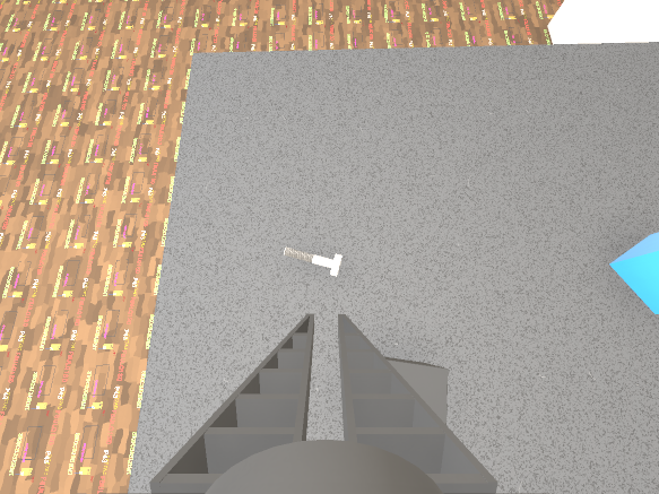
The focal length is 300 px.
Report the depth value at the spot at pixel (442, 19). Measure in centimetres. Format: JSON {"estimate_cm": 144.5}
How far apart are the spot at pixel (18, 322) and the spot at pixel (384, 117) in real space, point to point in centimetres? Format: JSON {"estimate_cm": 142.3}
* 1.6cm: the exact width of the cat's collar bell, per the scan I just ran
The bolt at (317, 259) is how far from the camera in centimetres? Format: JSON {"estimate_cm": 26.5}
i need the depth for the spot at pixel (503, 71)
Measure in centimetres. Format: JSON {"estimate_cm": 33.8}
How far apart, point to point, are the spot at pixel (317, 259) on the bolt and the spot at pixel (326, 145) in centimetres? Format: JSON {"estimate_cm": 12.6}
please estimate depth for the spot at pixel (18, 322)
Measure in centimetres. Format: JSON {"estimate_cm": 106.5}
